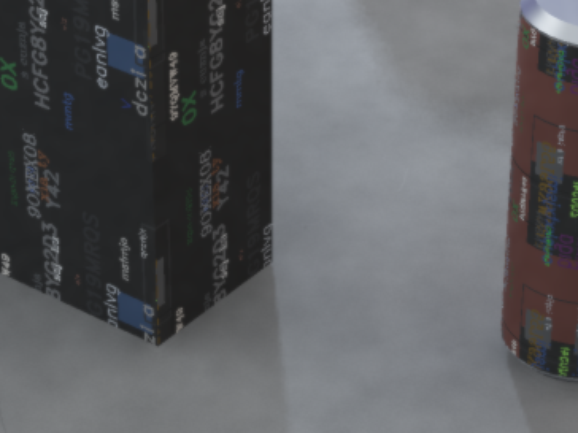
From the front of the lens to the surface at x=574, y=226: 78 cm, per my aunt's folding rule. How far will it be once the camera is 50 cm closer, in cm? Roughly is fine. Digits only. 28
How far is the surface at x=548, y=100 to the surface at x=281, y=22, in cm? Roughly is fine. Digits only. 28
